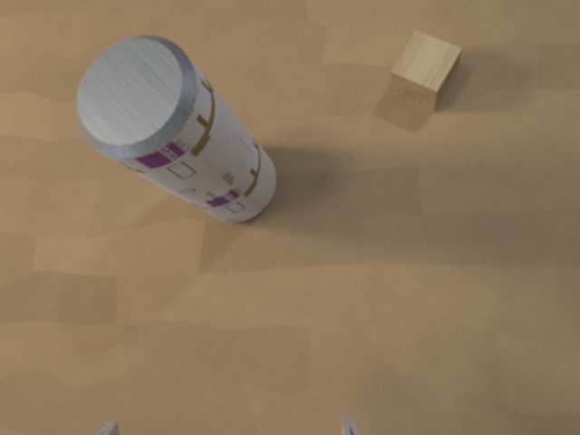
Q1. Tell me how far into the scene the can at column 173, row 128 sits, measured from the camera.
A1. 18.3 centimeters, roughly.

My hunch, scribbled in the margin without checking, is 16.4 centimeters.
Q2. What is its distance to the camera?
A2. I'd estimate 18.3 centimeters.

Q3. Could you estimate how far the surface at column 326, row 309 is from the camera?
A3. Approximately 28.7 centimeters.

